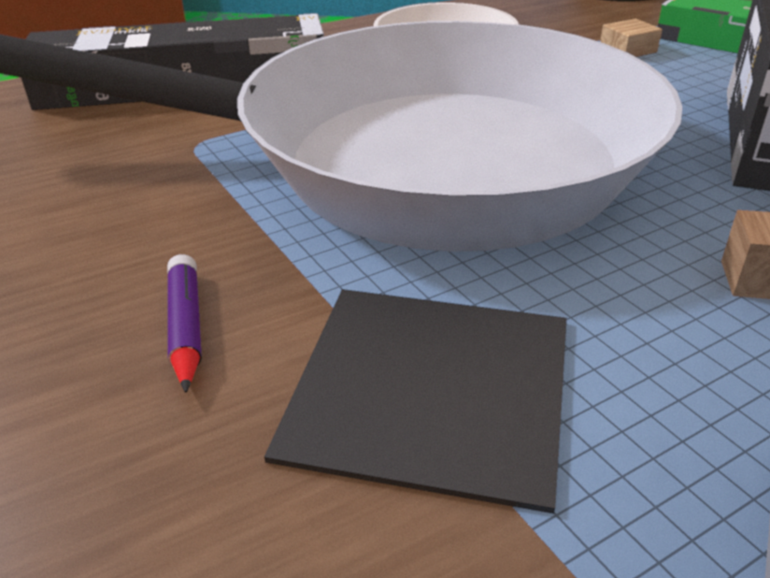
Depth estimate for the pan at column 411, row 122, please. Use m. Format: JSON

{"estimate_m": 0.471}

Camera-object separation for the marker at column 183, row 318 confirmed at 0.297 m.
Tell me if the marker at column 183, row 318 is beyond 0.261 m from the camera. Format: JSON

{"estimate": true}

